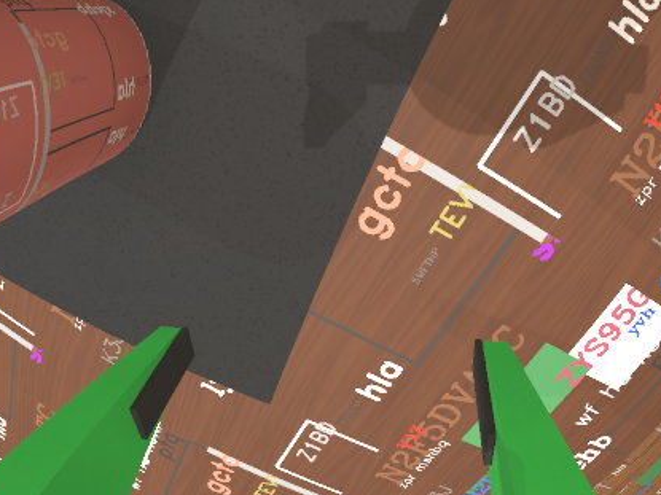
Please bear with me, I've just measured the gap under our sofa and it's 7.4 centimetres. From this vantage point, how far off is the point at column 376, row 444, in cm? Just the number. 26.1
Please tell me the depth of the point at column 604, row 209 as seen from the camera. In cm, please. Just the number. 19.4
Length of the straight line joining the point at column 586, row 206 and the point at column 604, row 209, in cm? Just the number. 0.8
